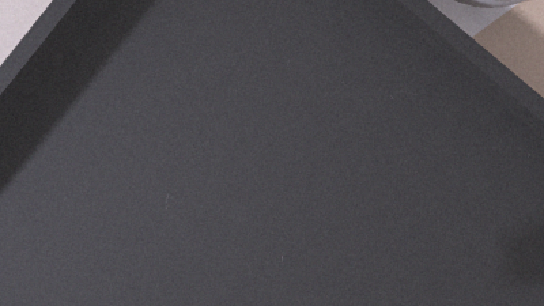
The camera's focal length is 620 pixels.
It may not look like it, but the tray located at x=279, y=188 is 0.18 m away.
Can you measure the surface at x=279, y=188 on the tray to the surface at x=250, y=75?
~0.03 m

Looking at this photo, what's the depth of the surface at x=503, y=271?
~0.18 m

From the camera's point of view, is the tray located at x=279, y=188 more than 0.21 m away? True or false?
False

